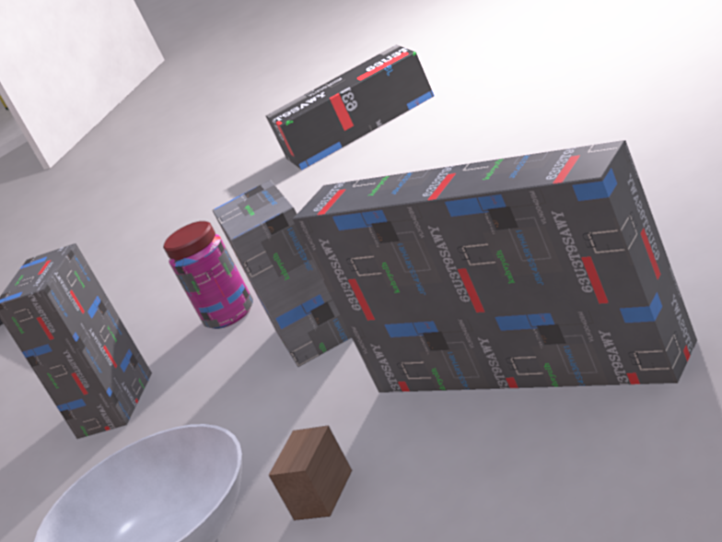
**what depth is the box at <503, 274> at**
Approx. 1024 millimetres

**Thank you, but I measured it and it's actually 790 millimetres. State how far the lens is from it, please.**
790 millimetres

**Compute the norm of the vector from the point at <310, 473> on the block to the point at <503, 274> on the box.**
Approx. 167 millimetres

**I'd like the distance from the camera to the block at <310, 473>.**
Approx. 796 millimetres

